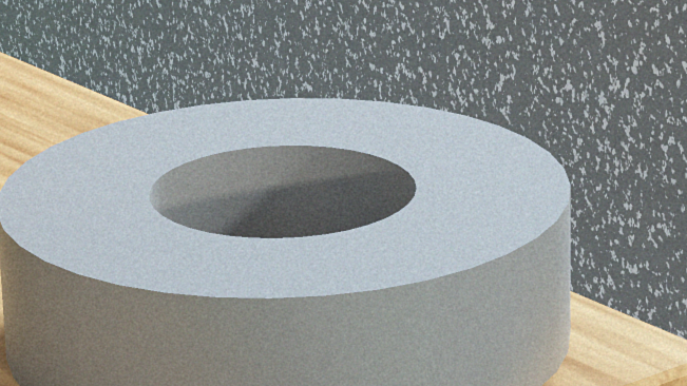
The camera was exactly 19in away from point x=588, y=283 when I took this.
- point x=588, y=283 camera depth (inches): 19
